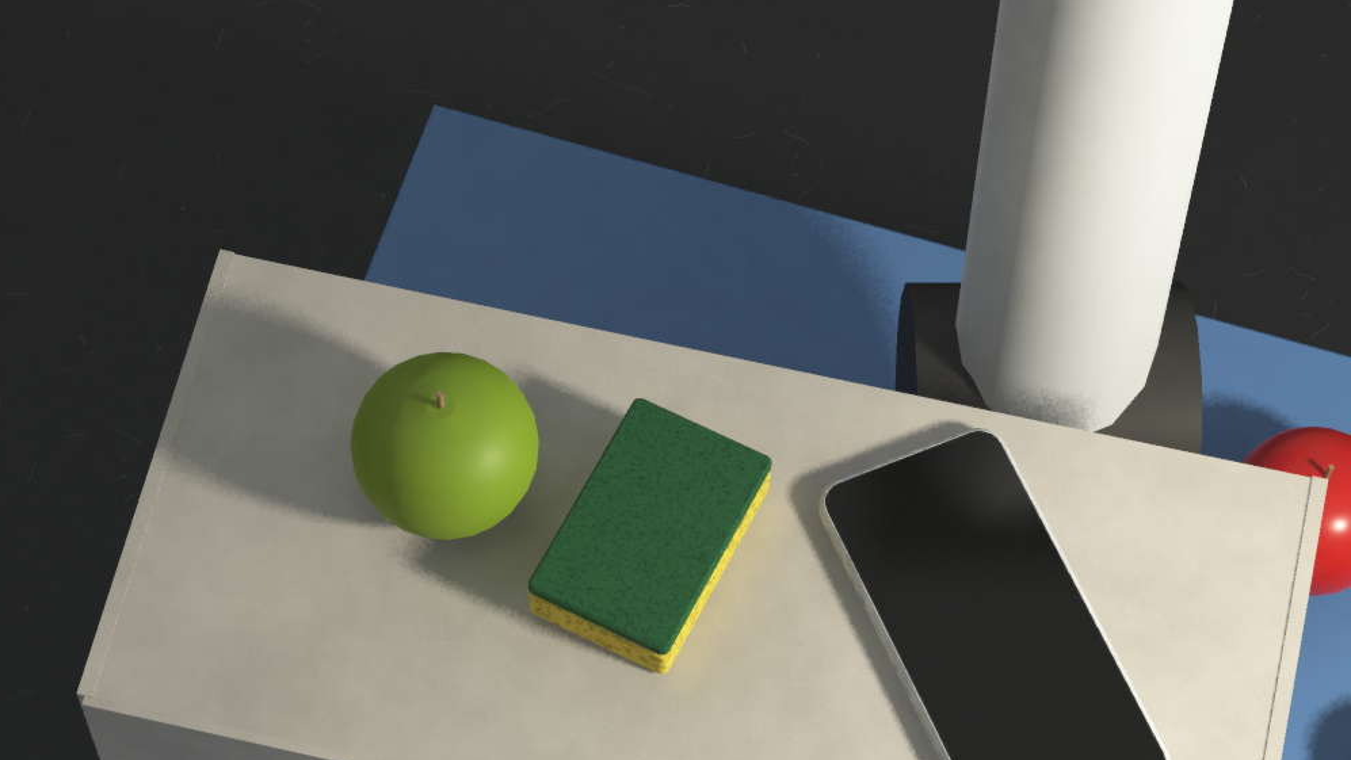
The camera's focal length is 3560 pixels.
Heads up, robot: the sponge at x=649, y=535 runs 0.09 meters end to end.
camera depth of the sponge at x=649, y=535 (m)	1.28
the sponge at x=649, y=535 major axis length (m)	0.09
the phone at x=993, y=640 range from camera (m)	1.28
